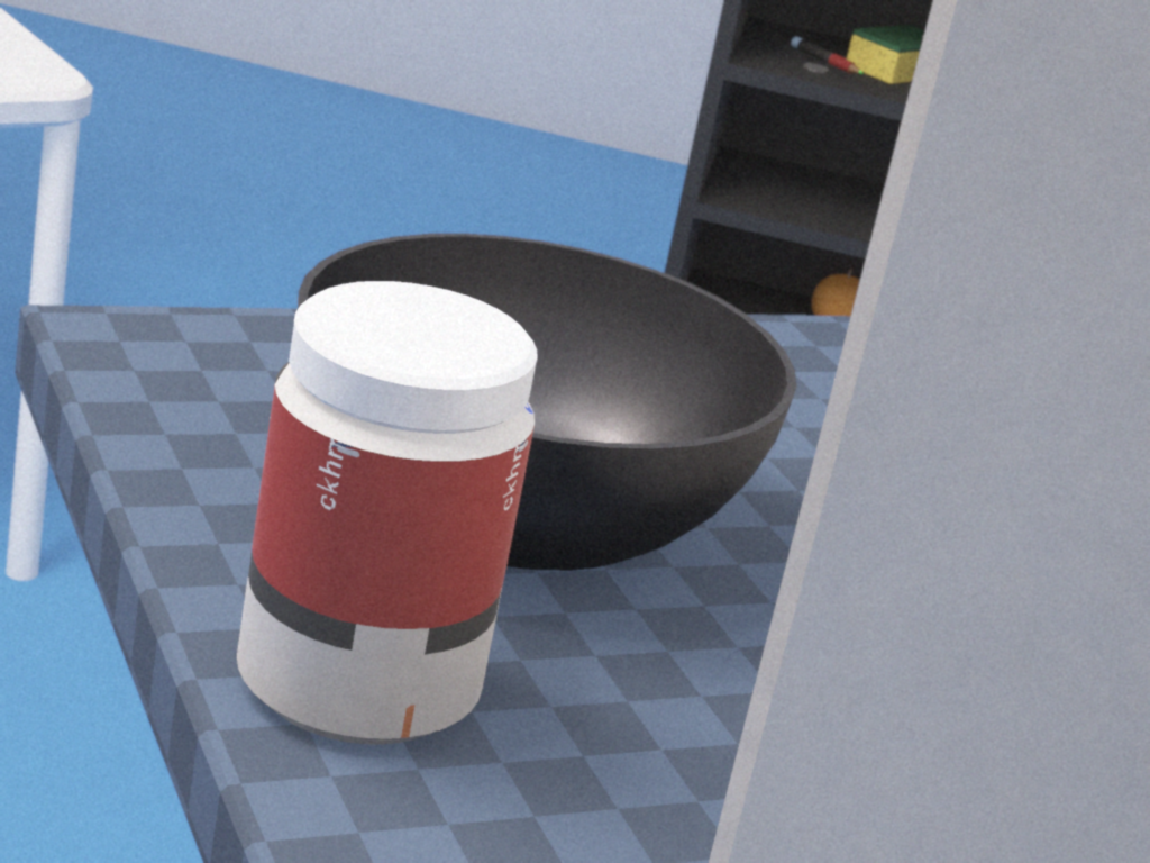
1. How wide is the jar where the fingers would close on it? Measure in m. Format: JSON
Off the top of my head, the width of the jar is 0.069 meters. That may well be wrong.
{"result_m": 0.065}
